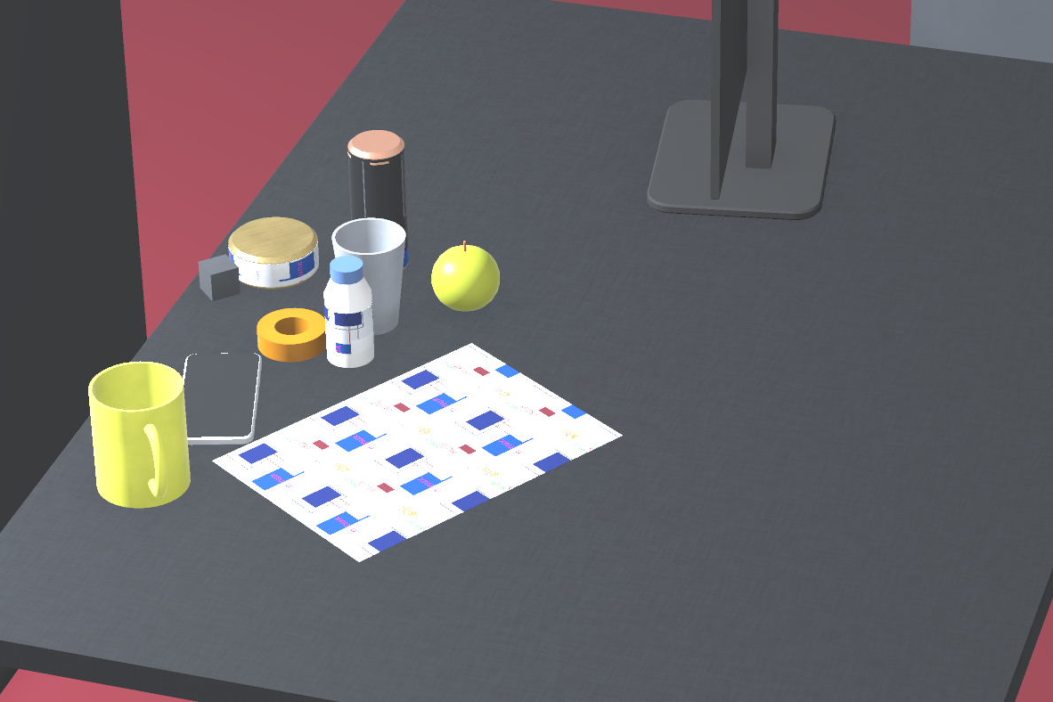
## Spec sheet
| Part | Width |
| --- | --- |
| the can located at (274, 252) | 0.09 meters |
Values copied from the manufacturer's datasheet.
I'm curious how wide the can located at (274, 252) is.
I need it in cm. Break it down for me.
Real size ≈ 9.0 cm (as stated)
Answer: 9.0 cm
